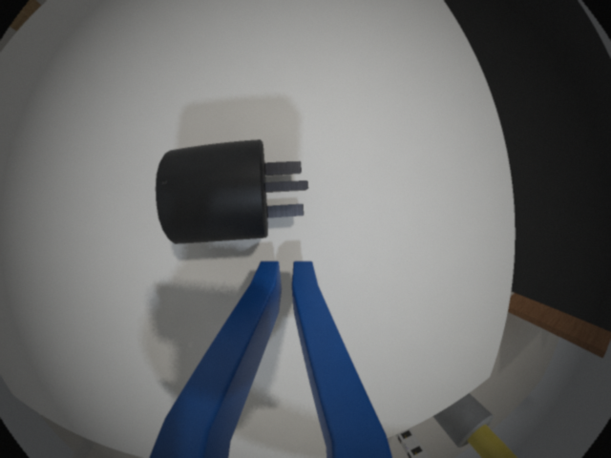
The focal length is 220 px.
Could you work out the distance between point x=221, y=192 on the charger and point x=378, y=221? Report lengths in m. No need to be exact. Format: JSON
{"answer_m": 0.1}
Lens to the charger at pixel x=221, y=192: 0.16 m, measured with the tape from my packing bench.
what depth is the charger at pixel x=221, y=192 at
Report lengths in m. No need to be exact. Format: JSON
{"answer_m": 0.16}
